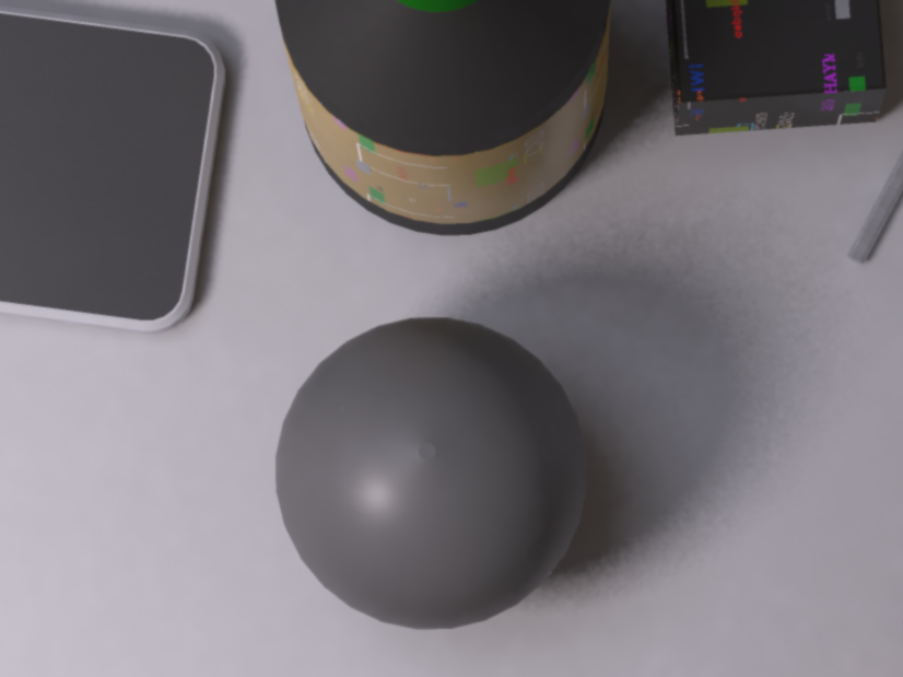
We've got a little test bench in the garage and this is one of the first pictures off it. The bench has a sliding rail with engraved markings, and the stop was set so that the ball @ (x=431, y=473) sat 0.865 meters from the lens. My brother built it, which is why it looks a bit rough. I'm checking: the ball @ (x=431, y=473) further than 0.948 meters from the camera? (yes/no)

no

